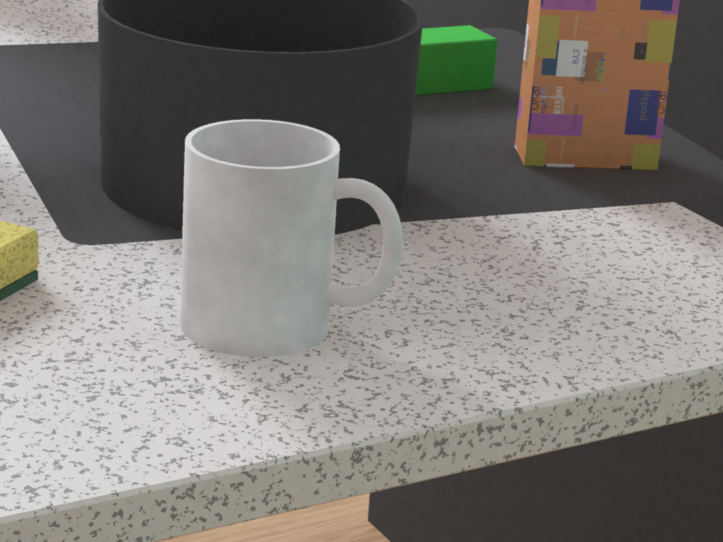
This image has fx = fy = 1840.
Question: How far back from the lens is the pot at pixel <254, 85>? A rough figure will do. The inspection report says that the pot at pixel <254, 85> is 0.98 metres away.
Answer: That's given as 0.98 metres.

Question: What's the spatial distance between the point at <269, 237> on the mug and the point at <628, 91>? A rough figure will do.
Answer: I get 0.37 metres.

